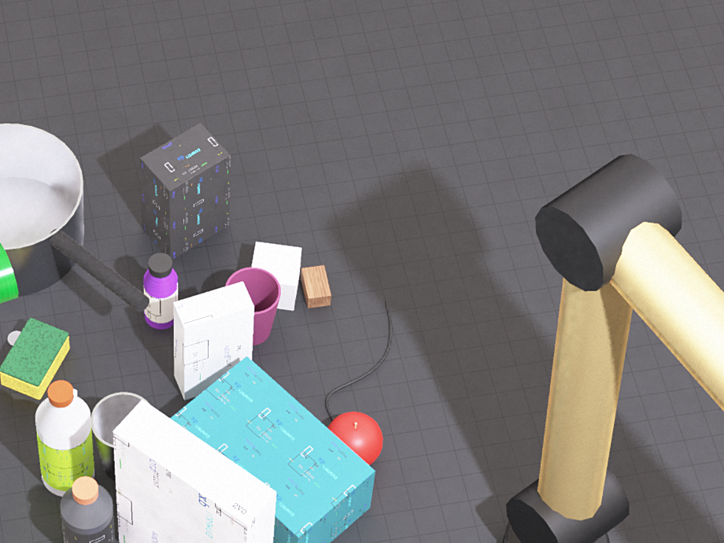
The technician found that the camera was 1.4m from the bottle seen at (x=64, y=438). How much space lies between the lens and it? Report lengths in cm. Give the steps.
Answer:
Depth = 140.0 cm (given)
There's nothing to calculate: the depth is 140.0 cm.
